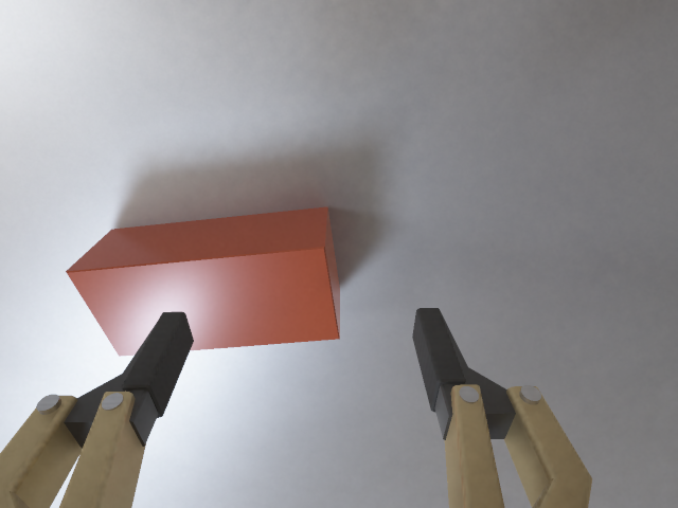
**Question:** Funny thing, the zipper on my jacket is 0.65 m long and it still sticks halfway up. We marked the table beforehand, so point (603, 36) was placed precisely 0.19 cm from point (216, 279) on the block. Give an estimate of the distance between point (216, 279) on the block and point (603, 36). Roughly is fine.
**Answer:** Roughly 0.19 m. The 0.19 cm figure must have the wrong number or unit.

